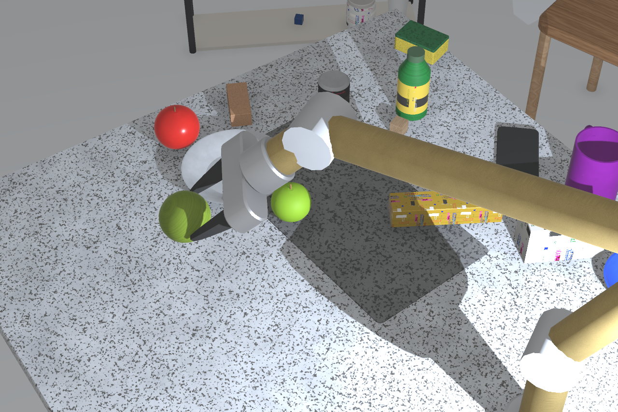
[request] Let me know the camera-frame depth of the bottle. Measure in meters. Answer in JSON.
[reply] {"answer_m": 1.87}
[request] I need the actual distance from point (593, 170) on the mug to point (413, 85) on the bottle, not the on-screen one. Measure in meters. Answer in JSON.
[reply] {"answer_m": 0.34}
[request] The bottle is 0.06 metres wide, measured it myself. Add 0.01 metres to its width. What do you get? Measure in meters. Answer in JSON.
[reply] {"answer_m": 0.07}
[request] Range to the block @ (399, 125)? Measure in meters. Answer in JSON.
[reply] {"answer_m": 2.04}
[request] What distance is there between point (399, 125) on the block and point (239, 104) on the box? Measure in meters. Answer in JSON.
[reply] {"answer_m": 0.31}
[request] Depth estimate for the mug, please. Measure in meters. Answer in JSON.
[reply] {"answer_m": 1.85}
